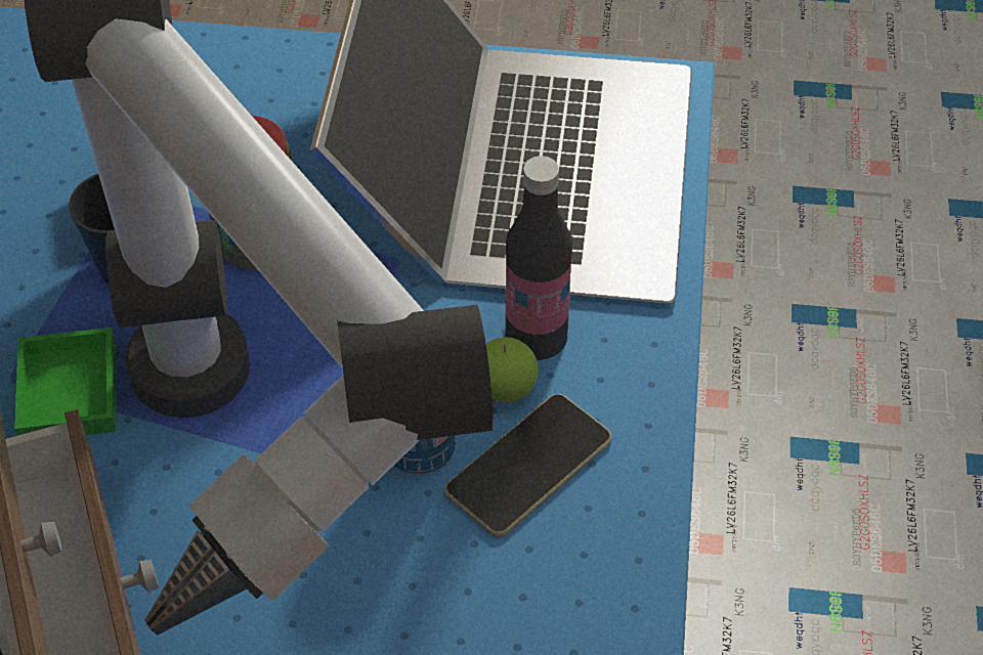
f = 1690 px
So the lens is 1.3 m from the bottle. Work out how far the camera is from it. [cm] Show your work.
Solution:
Depth: about 130.0 cm (given)
No estimate is needed, so the answer is 130.0 cm.
